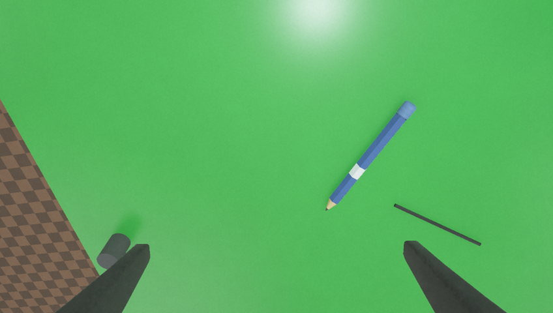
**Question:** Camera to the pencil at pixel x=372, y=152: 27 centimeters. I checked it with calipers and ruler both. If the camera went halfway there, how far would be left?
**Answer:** That comes to 13.5 centimeters.

